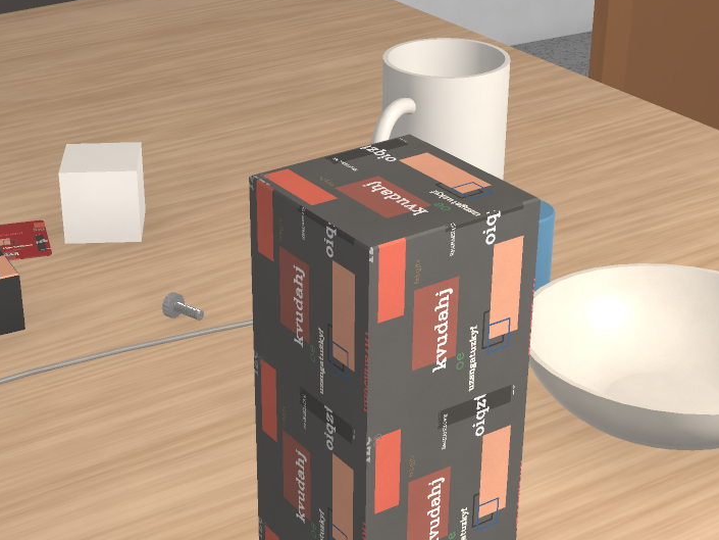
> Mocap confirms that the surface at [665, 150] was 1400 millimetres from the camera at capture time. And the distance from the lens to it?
1400 millimetres
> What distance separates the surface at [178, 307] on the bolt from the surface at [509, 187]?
approx. 445 millimetres
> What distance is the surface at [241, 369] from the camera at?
approx. 1034 millimetres
